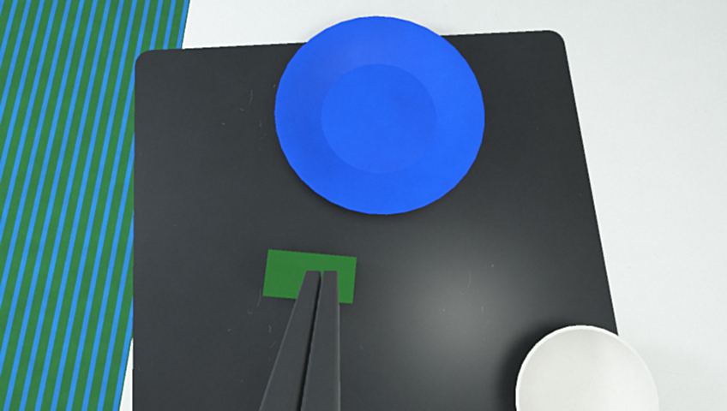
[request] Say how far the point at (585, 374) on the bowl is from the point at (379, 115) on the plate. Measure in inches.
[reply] Around 13.3 inches, point to point.
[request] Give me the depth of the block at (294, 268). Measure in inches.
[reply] Somewhere near 15.4 inches.
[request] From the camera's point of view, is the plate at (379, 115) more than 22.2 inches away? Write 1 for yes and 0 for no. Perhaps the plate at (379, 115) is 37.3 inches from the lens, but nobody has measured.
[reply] 0
